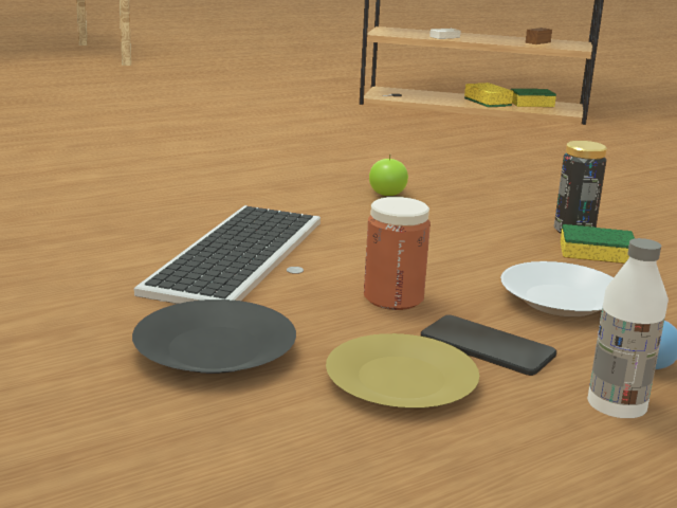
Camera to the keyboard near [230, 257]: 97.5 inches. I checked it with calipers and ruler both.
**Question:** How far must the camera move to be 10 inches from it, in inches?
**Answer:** 87.5 inches

